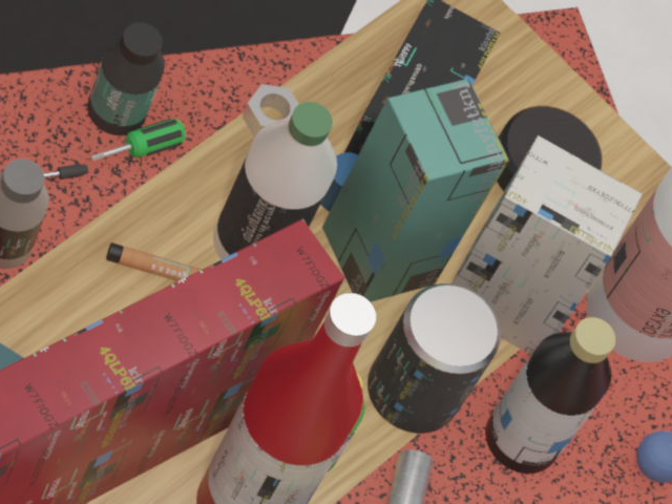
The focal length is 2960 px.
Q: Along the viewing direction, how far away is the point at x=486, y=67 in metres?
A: 2.42 meters
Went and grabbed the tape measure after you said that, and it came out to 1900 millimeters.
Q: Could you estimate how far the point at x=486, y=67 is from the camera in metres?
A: 1.9 meters
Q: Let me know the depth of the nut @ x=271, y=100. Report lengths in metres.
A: 1.83 meters
